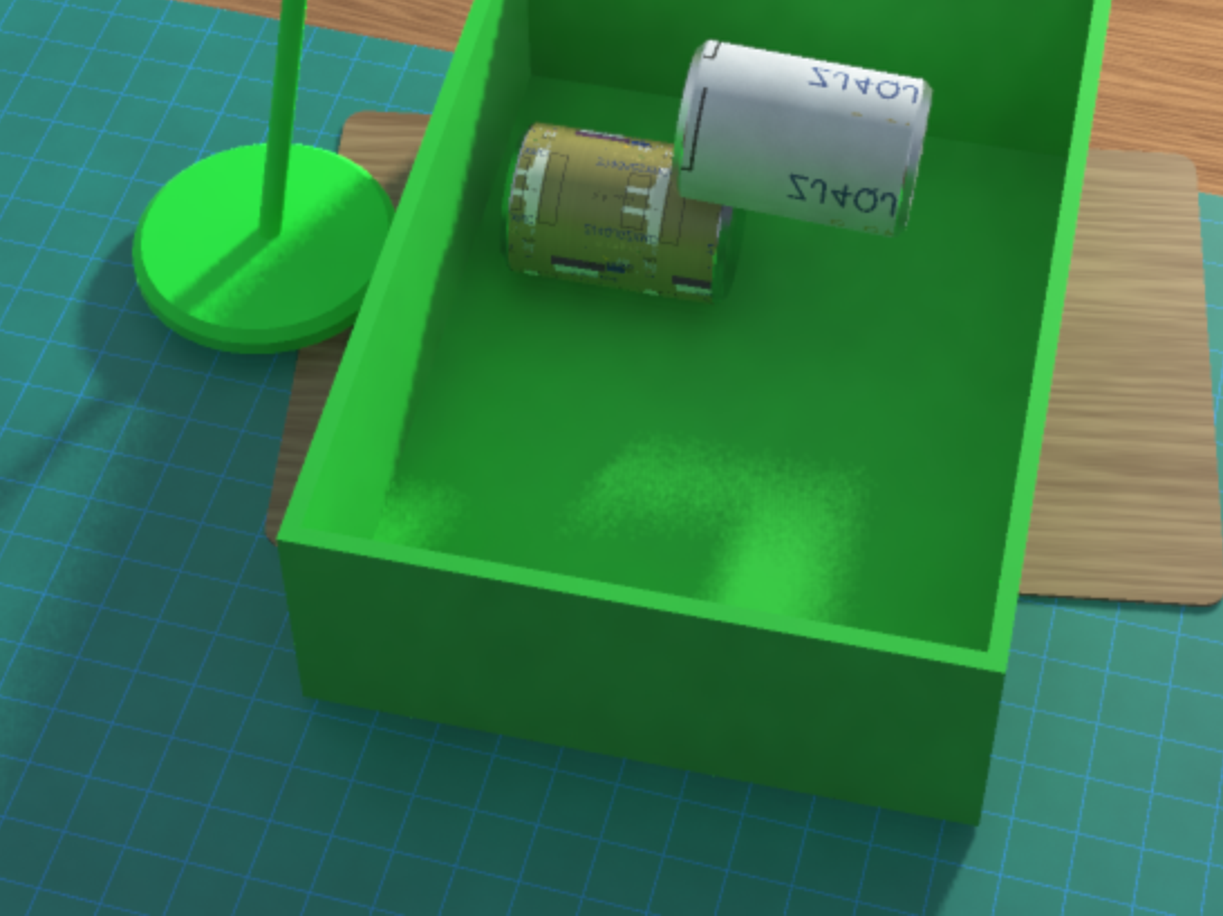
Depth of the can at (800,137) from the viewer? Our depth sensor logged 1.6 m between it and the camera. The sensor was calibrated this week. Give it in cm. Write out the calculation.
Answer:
Distance: about 160.0 cm (given)
No estimate is needed, so the answer is 160.0 cm.
